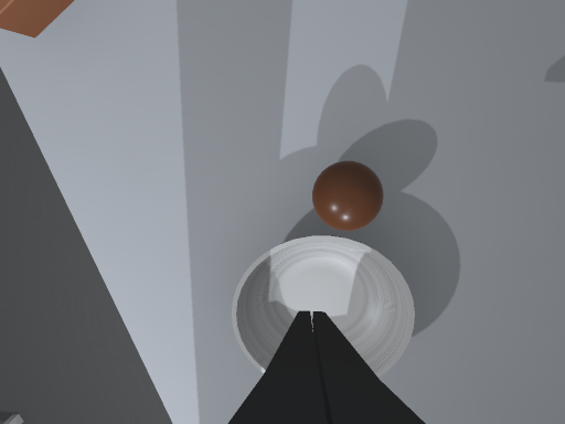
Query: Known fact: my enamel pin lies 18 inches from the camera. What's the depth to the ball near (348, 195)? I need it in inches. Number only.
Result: 6.4
